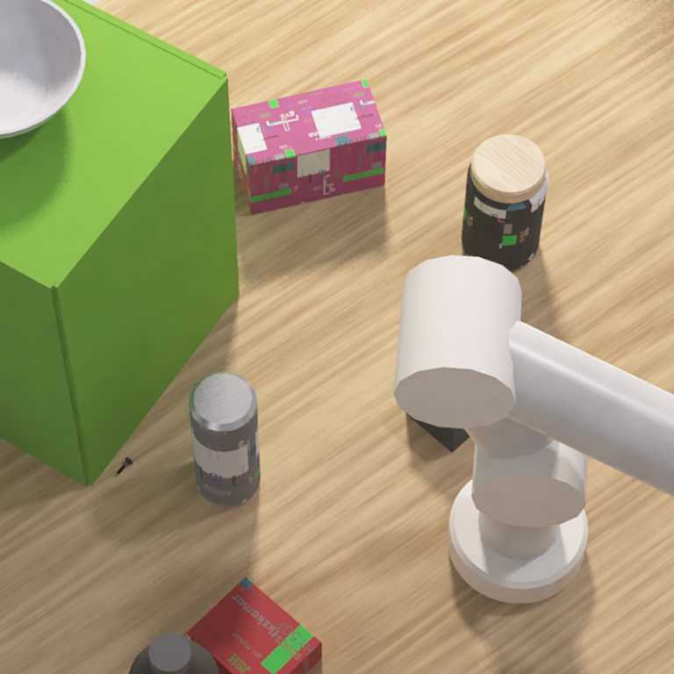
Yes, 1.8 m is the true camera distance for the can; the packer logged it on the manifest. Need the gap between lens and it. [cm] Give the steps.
Depth = 180.0 cm, as given
So the depth is 180.0 cm.
